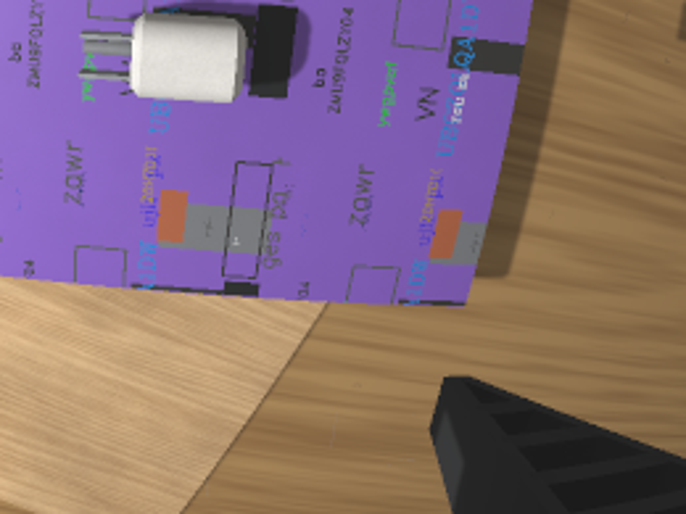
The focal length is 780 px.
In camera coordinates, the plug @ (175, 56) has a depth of 225 millimetres.
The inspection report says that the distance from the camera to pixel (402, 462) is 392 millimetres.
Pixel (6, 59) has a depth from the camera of 238 millimetres.
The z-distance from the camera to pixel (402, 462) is 392 millimetres.
